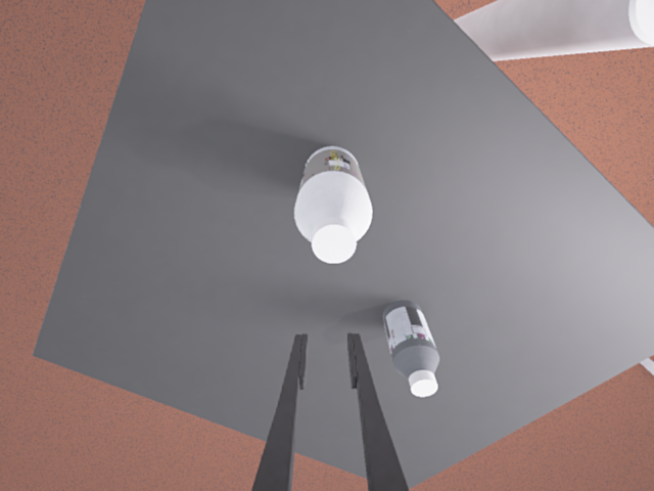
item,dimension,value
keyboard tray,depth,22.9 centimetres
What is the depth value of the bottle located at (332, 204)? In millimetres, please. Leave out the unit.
220
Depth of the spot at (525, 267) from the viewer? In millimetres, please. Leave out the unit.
412
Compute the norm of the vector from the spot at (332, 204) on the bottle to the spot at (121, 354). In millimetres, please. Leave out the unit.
498
